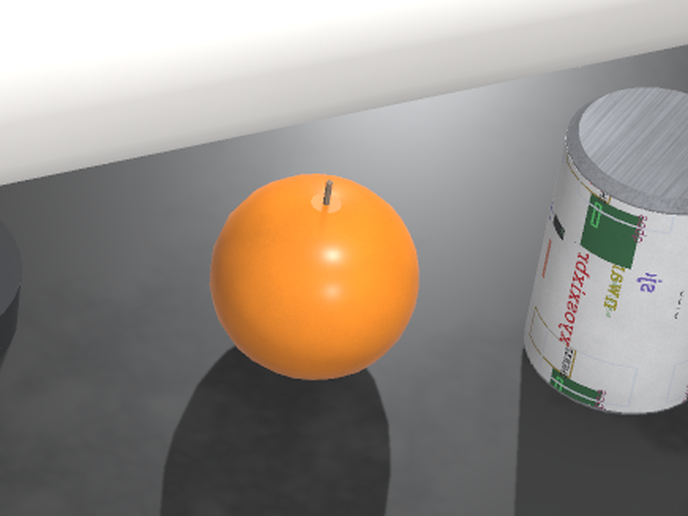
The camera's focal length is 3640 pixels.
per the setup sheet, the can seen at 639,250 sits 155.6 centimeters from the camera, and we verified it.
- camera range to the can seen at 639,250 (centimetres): 155.6
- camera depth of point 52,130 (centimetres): 96.5
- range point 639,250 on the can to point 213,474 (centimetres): 20.6
